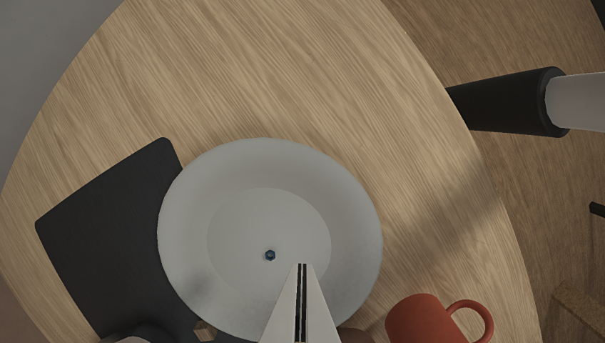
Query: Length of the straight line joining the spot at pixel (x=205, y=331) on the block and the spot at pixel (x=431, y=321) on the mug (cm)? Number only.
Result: 25.4
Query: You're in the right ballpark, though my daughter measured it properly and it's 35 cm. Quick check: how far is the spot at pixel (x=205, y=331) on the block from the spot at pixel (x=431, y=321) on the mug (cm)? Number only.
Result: 35
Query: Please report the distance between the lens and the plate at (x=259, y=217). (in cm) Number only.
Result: 36.9
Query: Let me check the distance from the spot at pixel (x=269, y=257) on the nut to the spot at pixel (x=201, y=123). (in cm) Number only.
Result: 20.7
